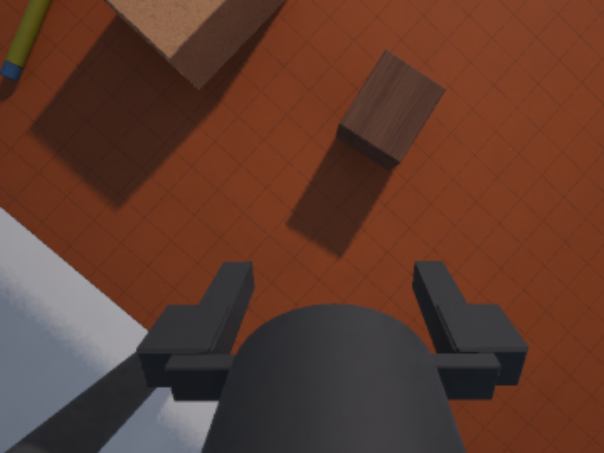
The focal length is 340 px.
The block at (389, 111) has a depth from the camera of 26.3 cm.
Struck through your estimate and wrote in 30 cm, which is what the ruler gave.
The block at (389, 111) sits 30 cm from the camera.
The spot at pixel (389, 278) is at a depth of 36 cm.
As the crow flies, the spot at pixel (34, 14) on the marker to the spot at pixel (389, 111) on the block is 35.7 cm.
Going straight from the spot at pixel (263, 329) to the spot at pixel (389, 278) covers 27.6 cm.
